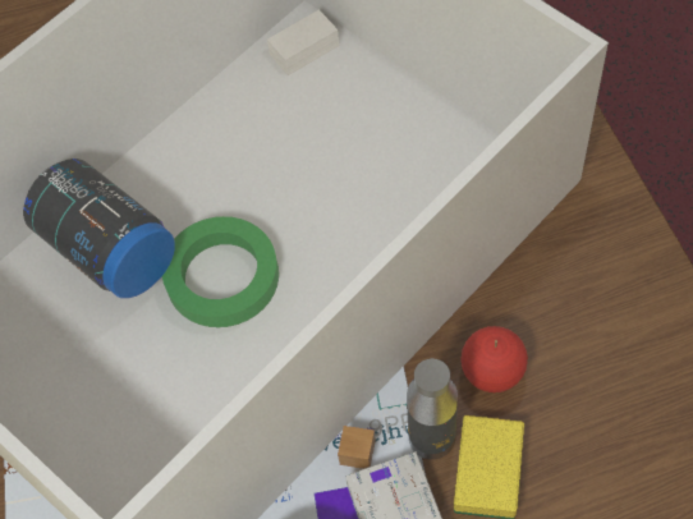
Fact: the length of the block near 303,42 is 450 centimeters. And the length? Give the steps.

450 centimeters can't be right, so I'll go by the picture.
Distance ≈ 131.0 cm
Opposite edges: (274, 59), (332, 25)
Size in the image = √((332 − 274)² + (59 − 25)²) = 67 px
Focal length ≈ 1190 px
Real size = distance × size in the image ÷ focal length = 131.0 × 67 ÷ 1190 = 7.4 cm
